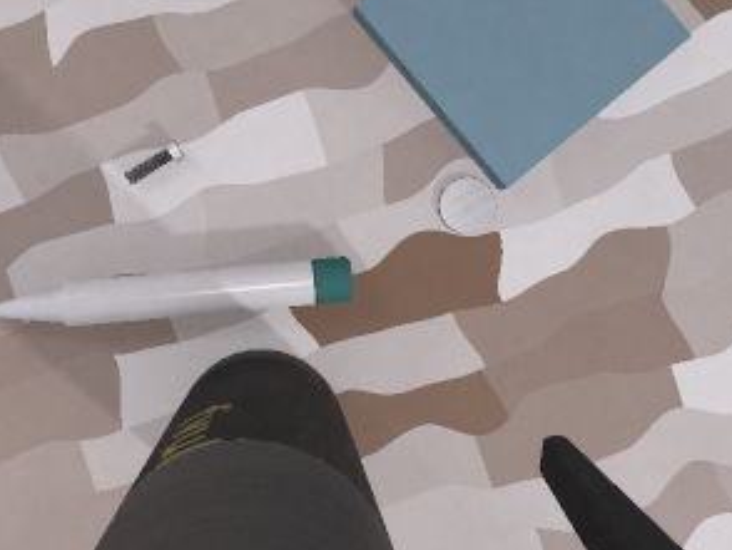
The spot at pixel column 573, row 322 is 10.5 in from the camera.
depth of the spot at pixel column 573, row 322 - 10.5 in
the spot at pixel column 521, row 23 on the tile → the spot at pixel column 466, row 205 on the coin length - 2.7 in
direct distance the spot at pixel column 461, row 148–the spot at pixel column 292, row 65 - 2.8 in
